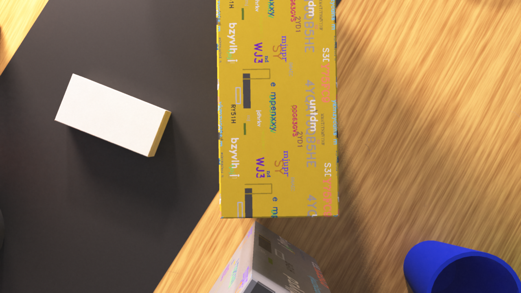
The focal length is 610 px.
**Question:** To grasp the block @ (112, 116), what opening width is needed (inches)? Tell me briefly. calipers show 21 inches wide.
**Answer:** 21 inches can't be right. It looks like about 1.6 inches.

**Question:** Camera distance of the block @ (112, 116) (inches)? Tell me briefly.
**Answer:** About 19.3 inches.

